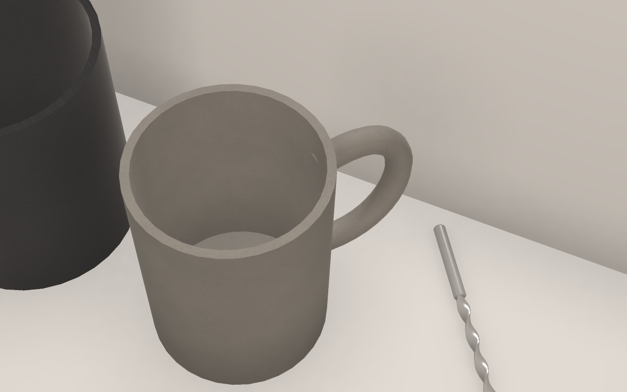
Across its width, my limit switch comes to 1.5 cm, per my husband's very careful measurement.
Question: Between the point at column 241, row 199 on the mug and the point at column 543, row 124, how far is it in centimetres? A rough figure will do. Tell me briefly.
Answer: Roughly 11 cm in a straight line.

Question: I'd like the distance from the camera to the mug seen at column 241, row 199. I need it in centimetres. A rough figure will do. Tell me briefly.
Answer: Around 36 cm.

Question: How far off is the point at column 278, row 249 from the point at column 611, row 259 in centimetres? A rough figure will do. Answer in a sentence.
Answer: My estimate is 16 cm.

